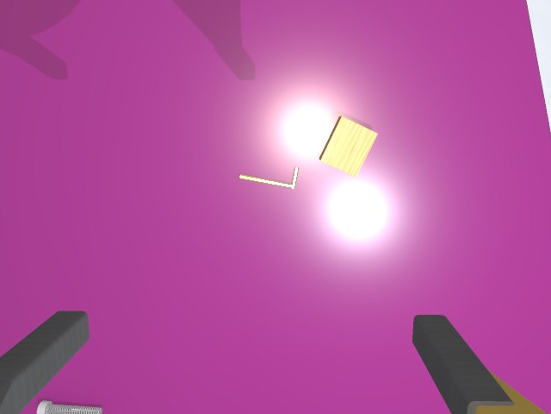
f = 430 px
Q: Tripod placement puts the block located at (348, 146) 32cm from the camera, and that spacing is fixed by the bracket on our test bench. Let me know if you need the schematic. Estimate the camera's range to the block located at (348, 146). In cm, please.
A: 32cm
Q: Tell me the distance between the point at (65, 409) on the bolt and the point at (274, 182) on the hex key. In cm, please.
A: 27.2cm
